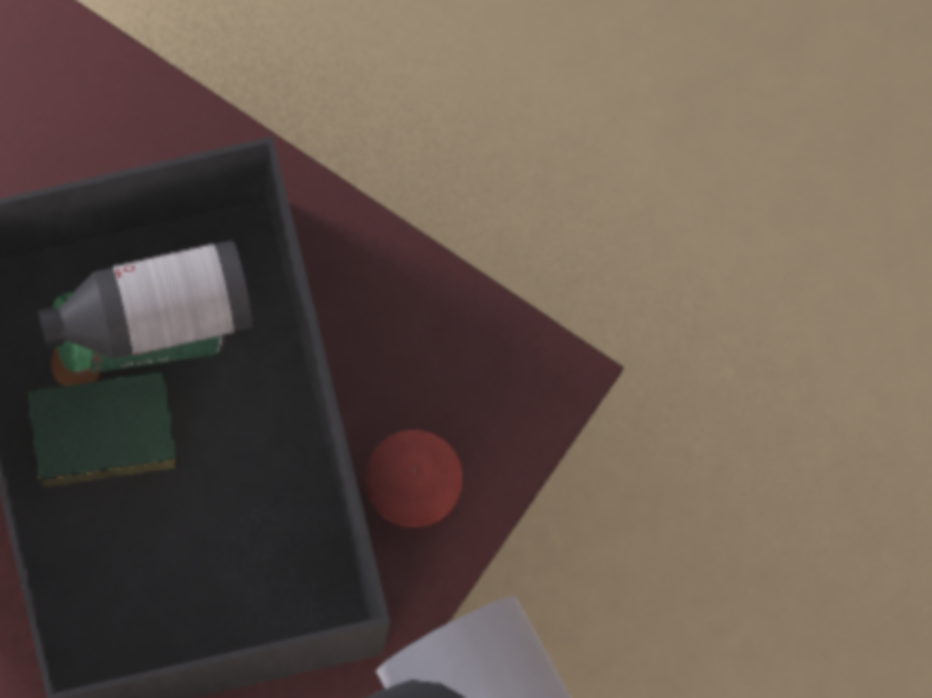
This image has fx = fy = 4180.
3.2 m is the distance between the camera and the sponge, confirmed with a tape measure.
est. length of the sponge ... 0.1 m.
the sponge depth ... 3.2 m.
